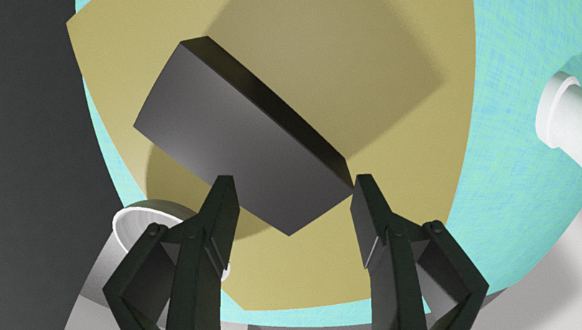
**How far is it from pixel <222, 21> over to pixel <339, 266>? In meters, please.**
The distance is about 0.282 metres.

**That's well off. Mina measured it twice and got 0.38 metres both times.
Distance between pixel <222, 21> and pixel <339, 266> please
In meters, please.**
0.38 metres, as you mentioned.

